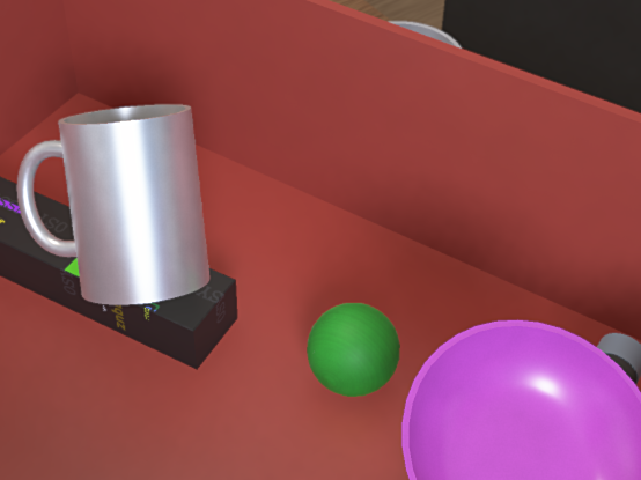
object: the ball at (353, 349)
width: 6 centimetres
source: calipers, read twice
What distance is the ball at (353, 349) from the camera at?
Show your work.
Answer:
Actual size ≈ 6.0 cm, as given
Edge pixels: (307, 349), (399, 349)
Apparent size = 399 - 307 = 92 px
Focal length ≈ 1120 px
Distance from the camera = focal length × actual size / apparent size = 1120 × 6.0 / 92 = 73.0 cm
